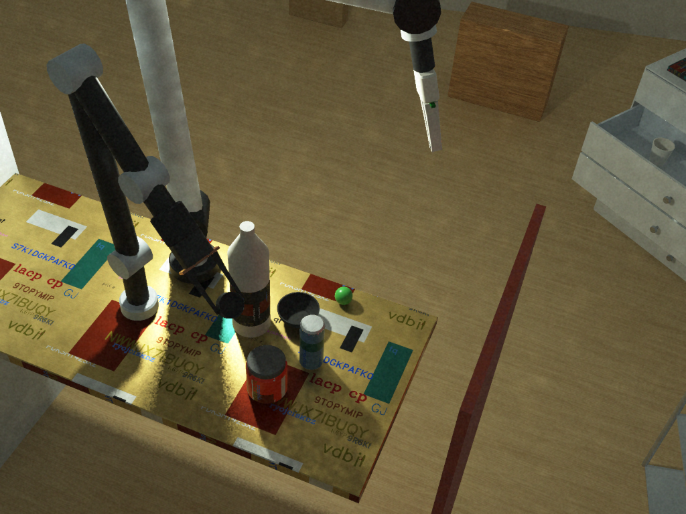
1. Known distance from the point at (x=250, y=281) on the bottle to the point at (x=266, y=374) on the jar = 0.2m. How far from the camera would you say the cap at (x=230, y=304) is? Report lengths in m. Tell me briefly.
1.7m from the camera.
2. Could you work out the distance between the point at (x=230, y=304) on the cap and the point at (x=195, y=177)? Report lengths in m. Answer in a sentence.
It comes to 0.3m.
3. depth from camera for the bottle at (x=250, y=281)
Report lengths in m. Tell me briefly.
1.7m from the camera.
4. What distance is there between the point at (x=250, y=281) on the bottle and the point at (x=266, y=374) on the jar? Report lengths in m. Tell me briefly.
According to the information above, 0.2m.
